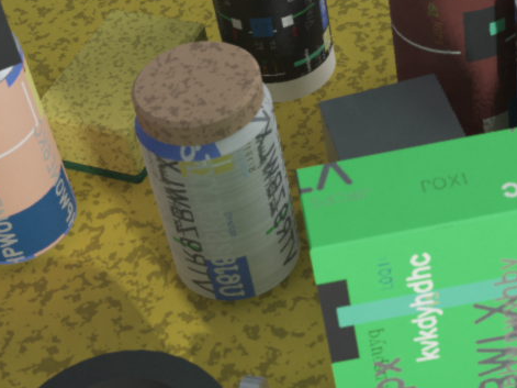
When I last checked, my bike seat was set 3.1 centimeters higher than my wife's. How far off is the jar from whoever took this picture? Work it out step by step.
True size ≈ 6.2 cm
Edge pixels: (152, 183), (282, 157)
Apparent size = √((282 − 152)² + (183 − 157)²) = 133 px
Focal length ≈ 1230 px
Distance from the camera = focal length × true size ÷ apparent size = 1230 × 6.2 ÷ 133 = 57.3 cm
